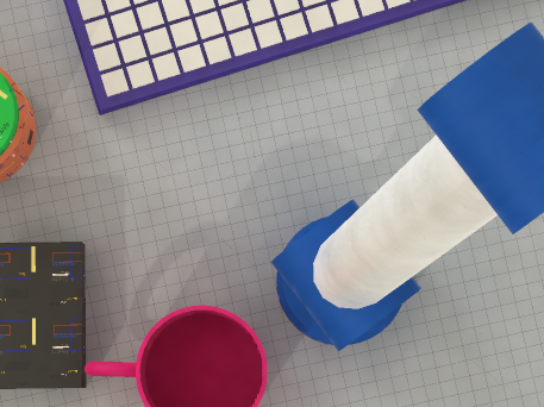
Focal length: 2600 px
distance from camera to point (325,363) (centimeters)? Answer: 184 cm
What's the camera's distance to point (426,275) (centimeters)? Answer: 185 cm
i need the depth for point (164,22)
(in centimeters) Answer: 184 cm
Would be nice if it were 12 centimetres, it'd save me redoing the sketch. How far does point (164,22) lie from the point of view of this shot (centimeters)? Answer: 184 cm
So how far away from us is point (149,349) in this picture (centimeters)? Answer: 183 cm
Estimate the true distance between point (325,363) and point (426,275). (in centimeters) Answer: 10 cm
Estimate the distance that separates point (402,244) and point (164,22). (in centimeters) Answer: 44 cm
